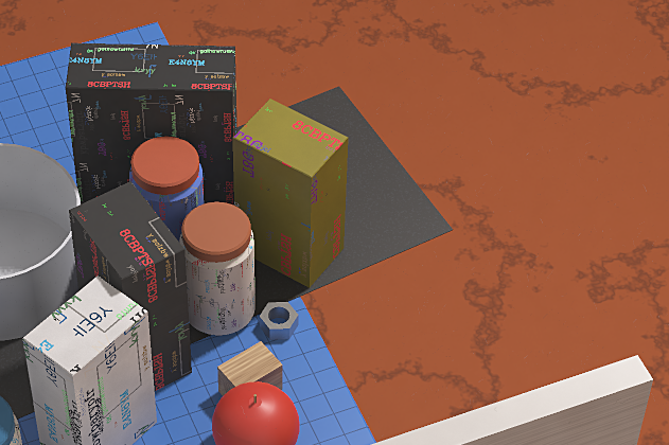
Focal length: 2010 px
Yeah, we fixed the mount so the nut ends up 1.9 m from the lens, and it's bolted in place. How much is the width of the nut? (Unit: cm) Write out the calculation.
Depth ≈ 190.0 cm (from the question)
Edge pixels: (260, 321), (297, 321)
Span in the image = 297 − 260 = 37 px
Actual span = depth × span in the image ÷ focal length = 190.0 × 37 ÷ 2010 = 3.5 cm
